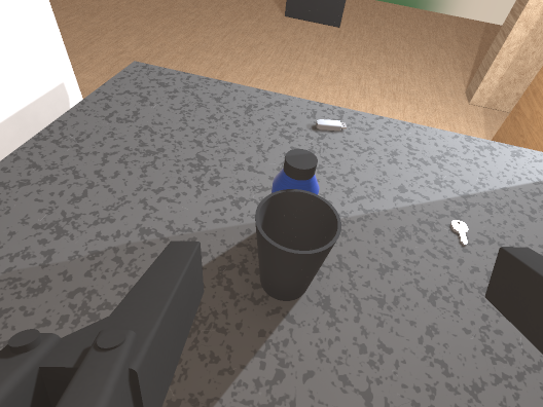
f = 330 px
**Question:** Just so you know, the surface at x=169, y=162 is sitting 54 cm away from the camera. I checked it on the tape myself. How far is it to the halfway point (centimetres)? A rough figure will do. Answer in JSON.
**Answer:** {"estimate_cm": 27}

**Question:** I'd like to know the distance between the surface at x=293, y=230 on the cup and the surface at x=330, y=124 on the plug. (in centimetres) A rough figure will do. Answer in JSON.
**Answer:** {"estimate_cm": 33}

